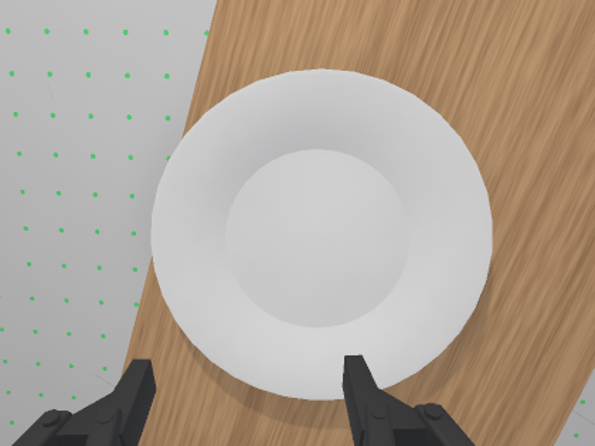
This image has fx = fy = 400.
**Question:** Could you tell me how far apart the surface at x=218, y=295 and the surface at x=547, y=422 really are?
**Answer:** 22.8 centimeters

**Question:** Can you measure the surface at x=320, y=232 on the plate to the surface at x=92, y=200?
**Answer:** 14.6 centimeters

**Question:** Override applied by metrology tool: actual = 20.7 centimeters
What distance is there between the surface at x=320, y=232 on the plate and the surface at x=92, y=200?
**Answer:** 20.7 centimeters

